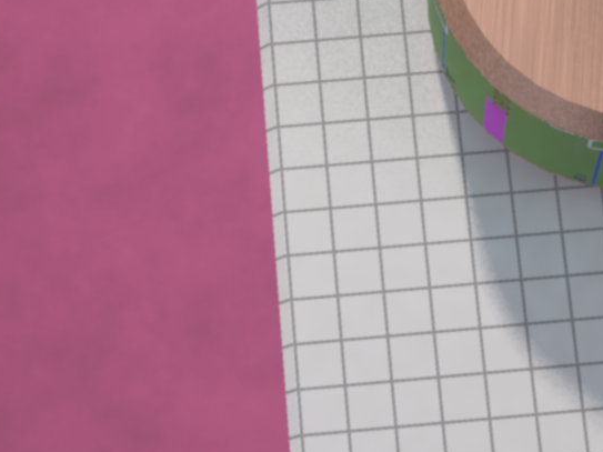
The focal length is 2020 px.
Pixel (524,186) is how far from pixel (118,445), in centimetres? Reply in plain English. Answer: It's about 91.9 centimetres.
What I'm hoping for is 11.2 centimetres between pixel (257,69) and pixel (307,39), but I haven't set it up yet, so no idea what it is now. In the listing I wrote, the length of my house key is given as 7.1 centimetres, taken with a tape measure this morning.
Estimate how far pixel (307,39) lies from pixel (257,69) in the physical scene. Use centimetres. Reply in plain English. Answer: Estimated: 95.8 centimetres.
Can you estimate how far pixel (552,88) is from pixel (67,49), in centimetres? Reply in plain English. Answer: About 103.5 centimetres, straight-line.
